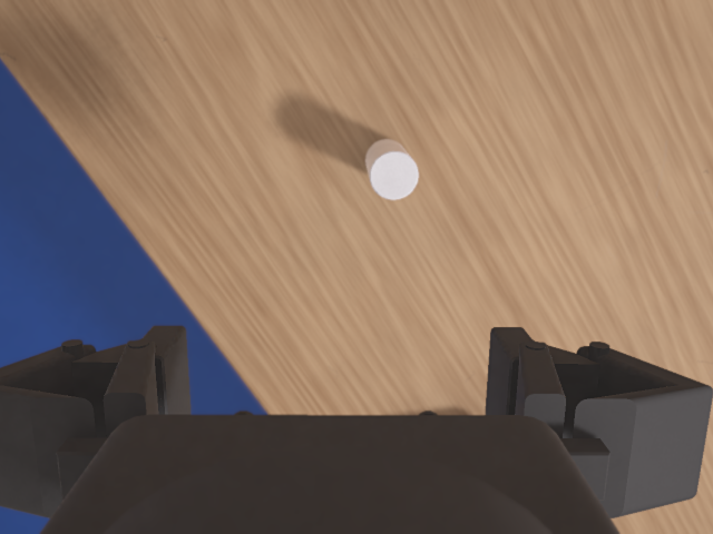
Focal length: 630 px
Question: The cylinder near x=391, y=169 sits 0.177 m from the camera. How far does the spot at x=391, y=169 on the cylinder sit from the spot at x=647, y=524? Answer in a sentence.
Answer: From the spot at x=391, y=169 on the cylinder to the spot at x=647, y=524 it is 0.188 m.

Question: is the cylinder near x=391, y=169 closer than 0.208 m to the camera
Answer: Yes.

